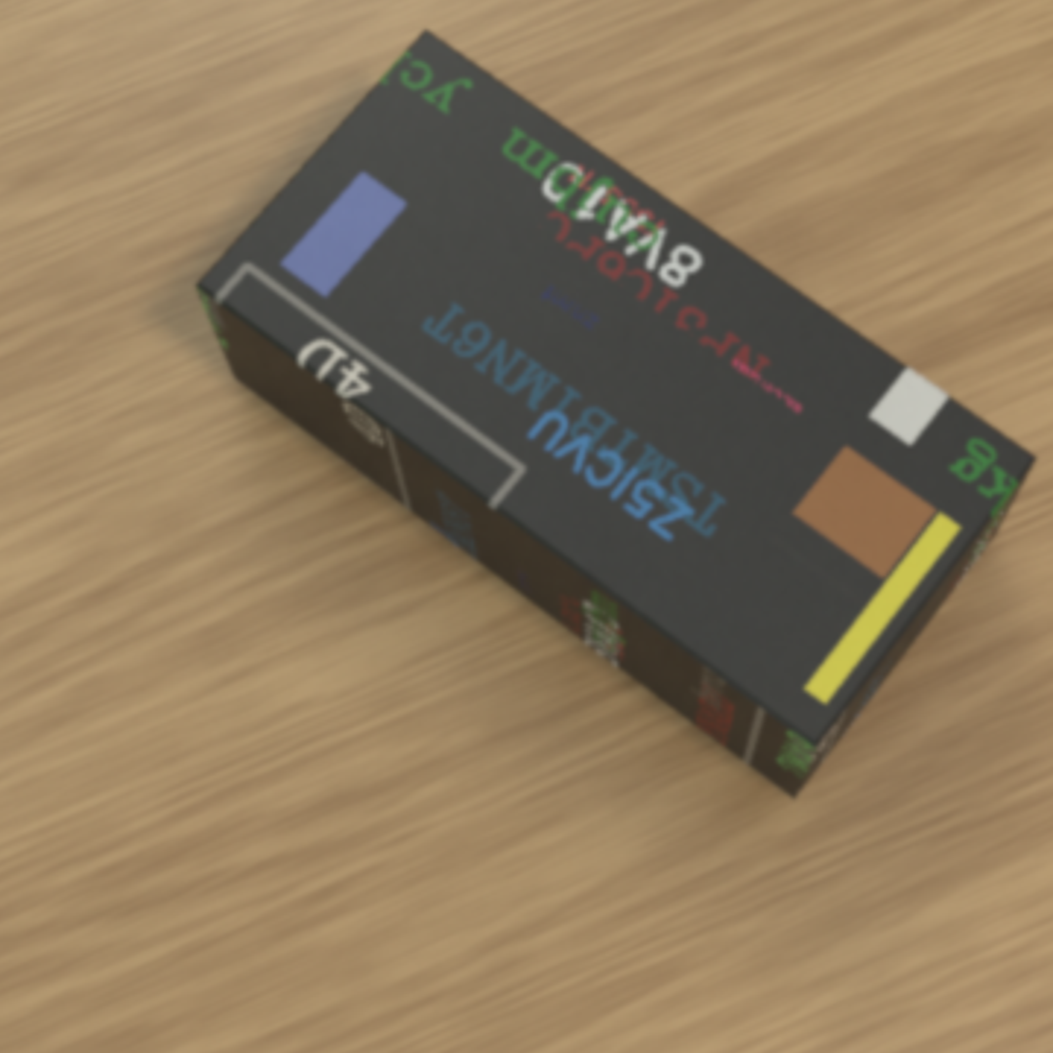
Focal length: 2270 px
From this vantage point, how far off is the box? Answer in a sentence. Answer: The camera is 39.6cm from the box.
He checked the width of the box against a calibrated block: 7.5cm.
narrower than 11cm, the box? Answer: yes
